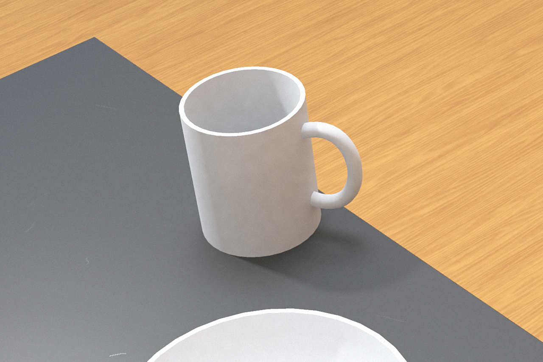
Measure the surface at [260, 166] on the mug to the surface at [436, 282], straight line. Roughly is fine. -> 0.13 m
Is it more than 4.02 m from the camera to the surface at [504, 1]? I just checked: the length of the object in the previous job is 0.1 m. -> no
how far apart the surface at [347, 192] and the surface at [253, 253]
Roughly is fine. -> 0.08 m
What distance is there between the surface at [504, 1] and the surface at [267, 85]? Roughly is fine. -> 1.69 m
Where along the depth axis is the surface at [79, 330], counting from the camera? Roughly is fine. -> 0.9 m
